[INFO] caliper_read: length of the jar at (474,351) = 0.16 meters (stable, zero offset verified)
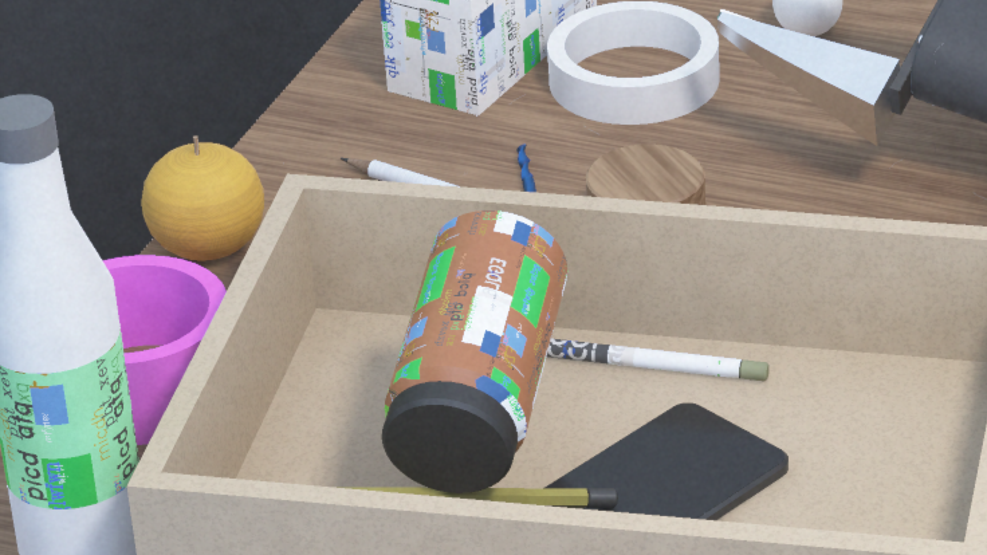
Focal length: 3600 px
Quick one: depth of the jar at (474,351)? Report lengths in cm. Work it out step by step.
Physical size = 16.0 cm (as stated)
Edge pixels: (434, 488), (515, 215)
Size in the image = sqrt((515 - 434)**2 + (488 - 215)**2) = 285 px
Depth = focal length * physical size / size in the image = 3600 * 16.0 / 285 = 202.1 cm
